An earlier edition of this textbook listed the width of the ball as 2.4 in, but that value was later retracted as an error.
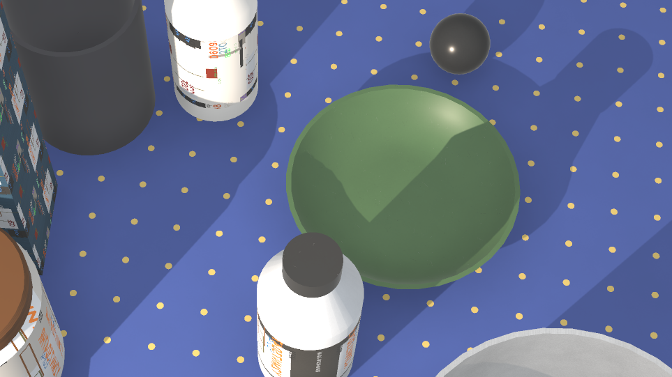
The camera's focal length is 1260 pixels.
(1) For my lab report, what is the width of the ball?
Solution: About 1.5 in
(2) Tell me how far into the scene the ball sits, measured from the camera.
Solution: About 31 in
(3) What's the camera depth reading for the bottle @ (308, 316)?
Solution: About 25 in
